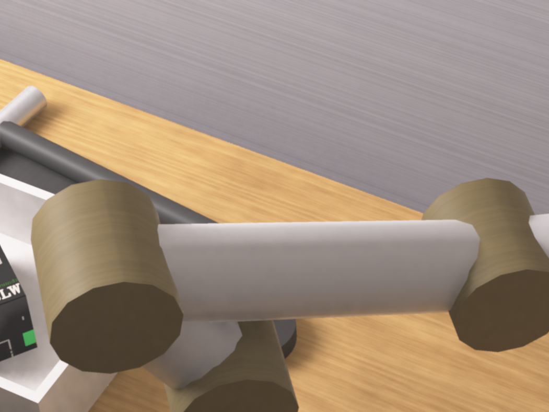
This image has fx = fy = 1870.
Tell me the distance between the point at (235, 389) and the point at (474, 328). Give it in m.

0.2

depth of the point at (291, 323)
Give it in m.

1.6

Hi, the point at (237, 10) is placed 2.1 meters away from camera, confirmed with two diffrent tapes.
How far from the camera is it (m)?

2.1

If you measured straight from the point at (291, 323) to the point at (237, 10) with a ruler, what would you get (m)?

0.6

